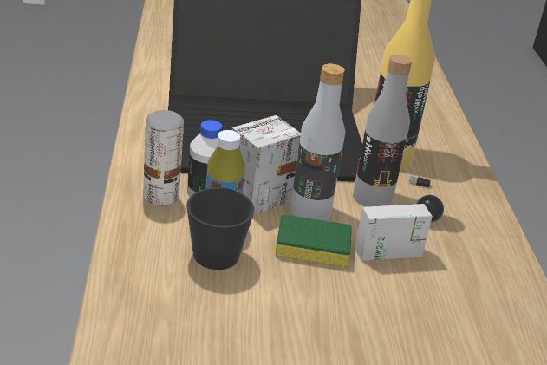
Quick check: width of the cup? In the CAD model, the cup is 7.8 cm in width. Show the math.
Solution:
Real span ≈ 7.8 cm (given)
There's nothing to calculate: the width is 7.8 cm.
